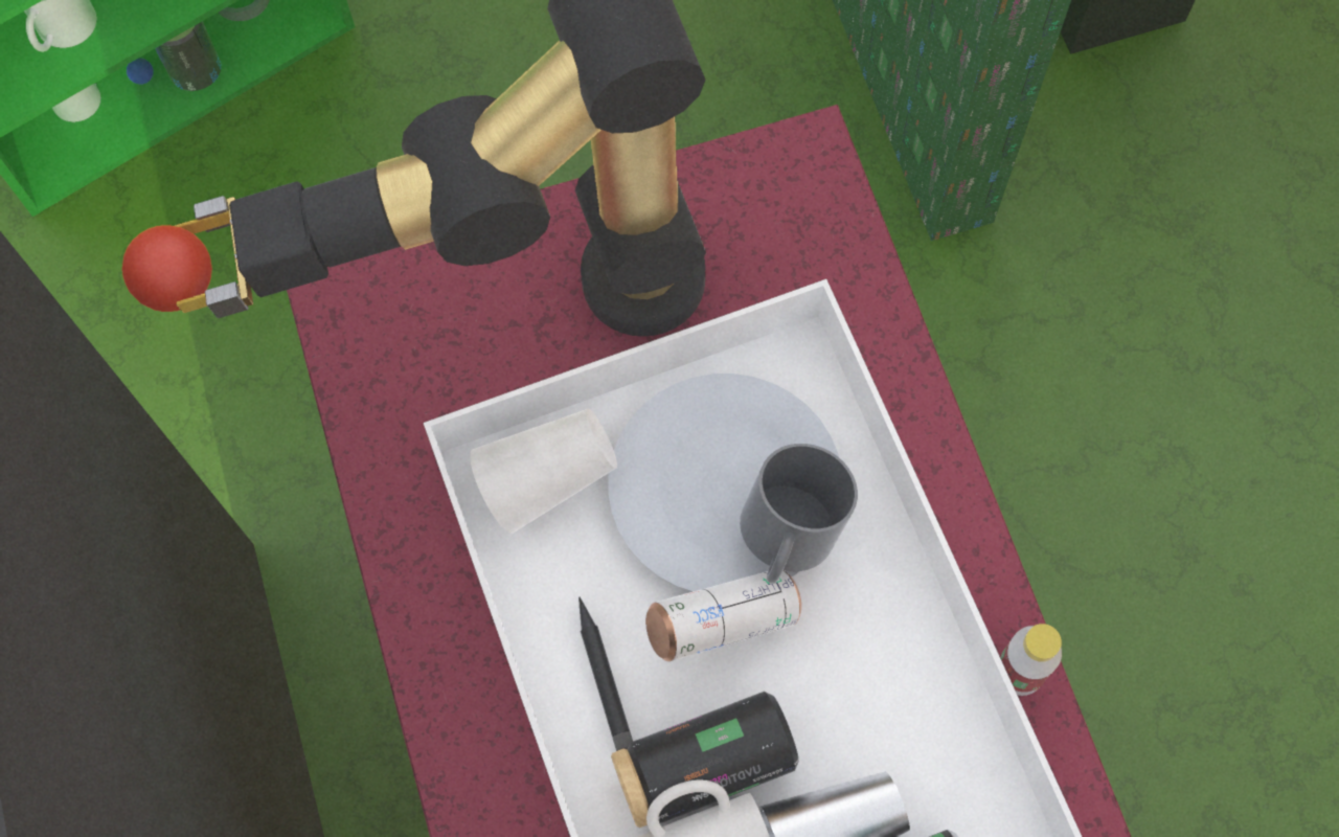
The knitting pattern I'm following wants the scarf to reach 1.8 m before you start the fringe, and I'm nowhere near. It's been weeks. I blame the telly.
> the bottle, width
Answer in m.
approx. 0.04 m
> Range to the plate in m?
approx. 1.67 m
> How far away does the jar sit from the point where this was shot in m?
approx. 1.51 m
